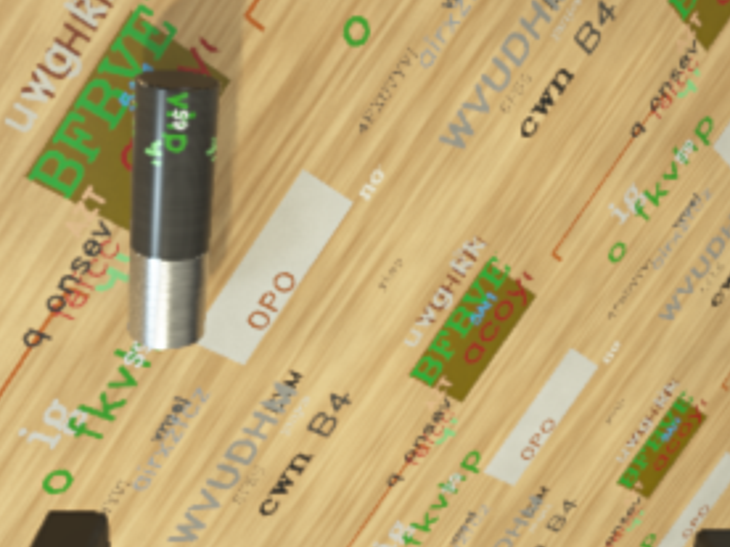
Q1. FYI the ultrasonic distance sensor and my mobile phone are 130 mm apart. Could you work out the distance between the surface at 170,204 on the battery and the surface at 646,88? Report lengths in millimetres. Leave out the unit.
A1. 187

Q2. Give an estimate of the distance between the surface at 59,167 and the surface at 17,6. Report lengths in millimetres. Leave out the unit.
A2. 41

